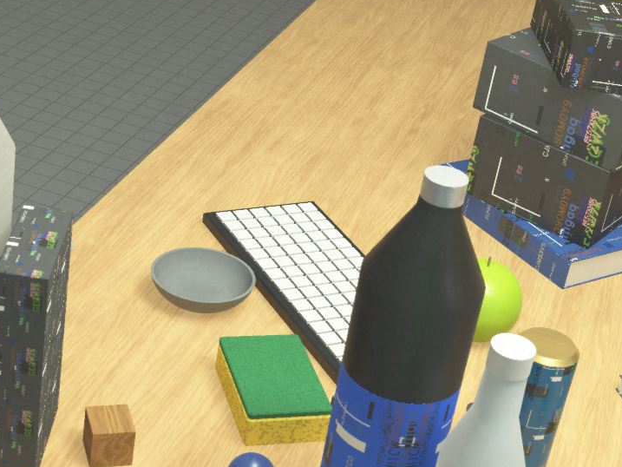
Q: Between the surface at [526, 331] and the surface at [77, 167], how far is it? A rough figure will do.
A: ~1.82 m
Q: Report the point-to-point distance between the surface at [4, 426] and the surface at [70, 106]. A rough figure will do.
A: ~2.06 m
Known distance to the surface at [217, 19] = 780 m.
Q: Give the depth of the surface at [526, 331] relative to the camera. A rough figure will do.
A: ~1.1 m
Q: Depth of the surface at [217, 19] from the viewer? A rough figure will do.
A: About 3.61 m, going by the photo. Is 780 m a typo?
